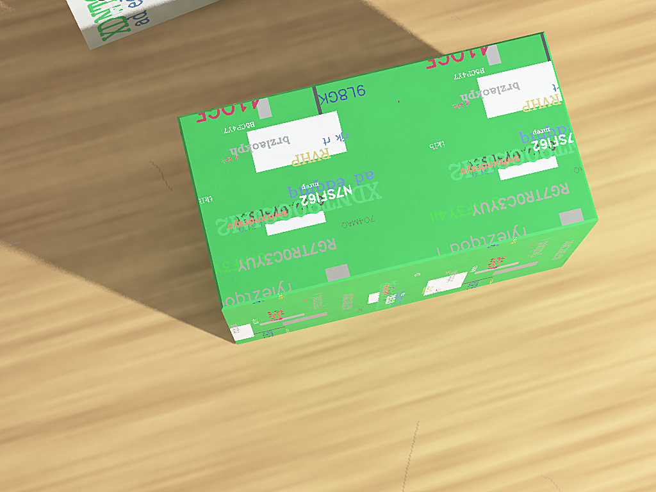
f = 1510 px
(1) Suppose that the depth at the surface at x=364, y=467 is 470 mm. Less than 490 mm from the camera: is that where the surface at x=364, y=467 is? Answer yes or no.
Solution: Yes
